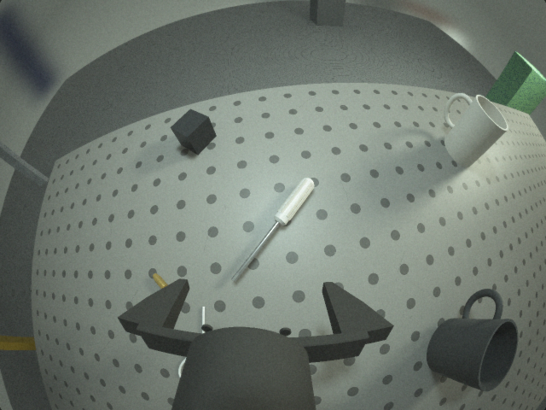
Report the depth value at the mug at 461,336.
131 millimetres

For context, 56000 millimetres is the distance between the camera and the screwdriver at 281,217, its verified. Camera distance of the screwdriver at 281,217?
That 56000 millimetres doesn't fit this picture. I'd estimate 236 millimetres.

